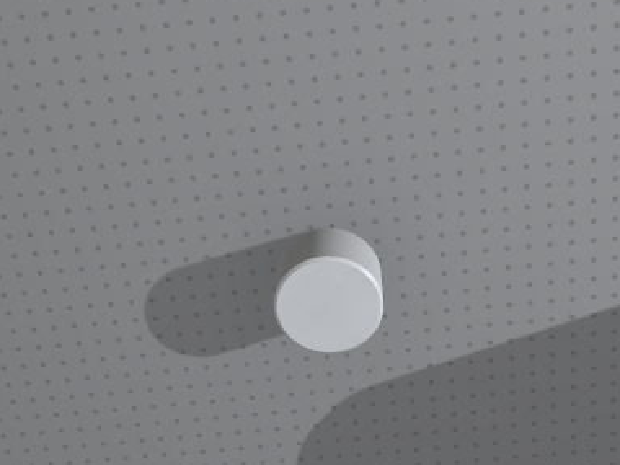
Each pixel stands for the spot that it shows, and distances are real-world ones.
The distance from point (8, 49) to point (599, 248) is 9 in.
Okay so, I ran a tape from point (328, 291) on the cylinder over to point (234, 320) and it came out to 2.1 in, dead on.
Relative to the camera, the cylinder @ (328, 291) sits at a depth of 12.1 in.
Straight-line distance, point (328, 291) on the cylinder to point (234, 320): 2.1 in.
